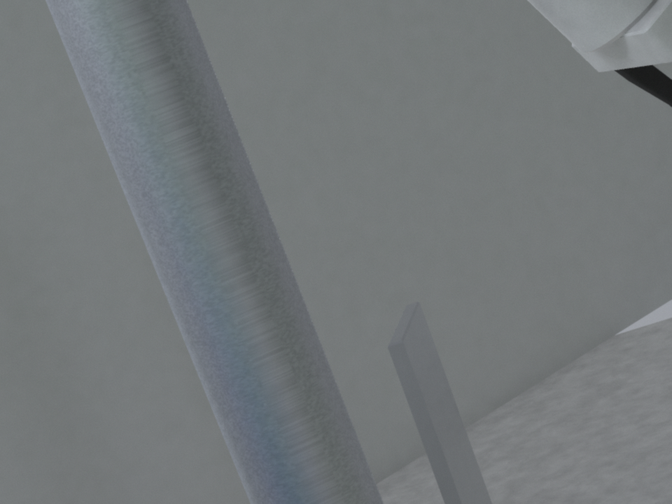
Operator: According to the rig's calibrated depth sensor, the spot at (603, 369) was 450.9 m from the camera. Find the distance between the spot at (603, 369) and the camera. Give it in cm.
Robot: That 450.9 m doesn't fit this picture. I'd estimate 450.9 cm.
